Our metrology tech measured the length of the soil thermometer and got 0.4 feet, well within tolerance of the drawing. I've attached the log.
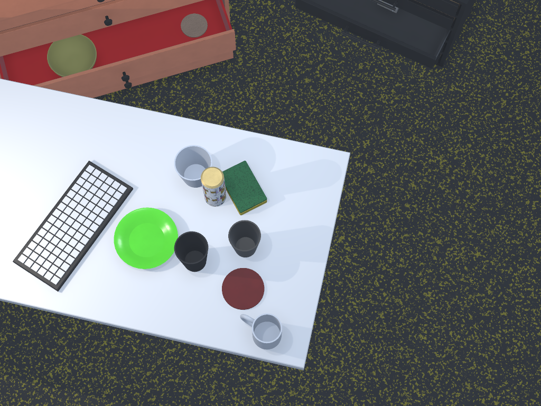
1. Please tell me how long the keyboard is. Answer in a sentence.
The span of the keyboard along its longest direction is 1 foot.
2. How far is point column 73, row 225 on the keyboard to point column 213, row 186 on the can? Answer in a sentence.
As the crow flies, point column 73, row 225 on the keyboard to point column 213, row 186 on the can is 1.2 feet.
